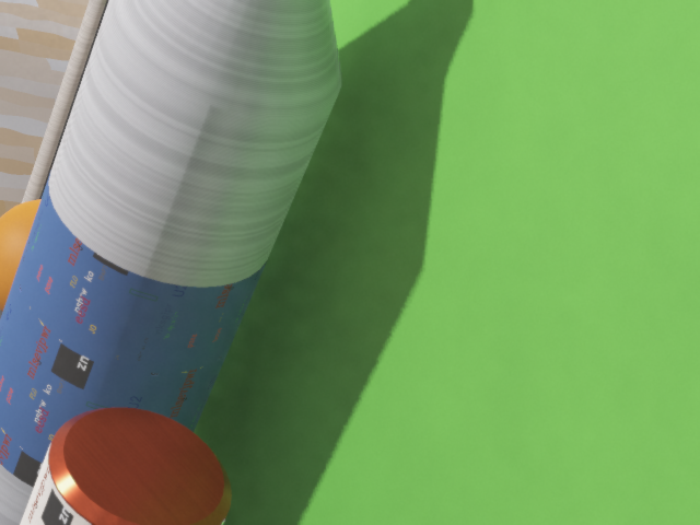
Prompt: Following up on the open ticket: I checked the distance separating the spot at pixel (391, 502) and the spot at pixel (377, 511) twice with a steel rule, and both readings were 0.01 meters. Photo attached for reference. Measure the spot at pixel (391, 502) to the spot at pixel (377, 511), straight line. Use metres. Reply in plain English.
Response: I get 0.01 meters.

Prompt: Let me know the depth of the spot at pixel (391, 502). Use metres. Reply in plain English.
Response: 0.76 meters from the camera.

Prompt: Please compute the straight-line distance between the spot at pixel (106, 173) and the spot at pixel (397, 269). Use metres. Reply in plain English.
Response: 0.115 meters

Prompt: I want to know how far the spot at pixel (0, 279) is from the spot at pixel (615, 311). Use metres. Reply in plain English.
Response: I get 0.369 meters.

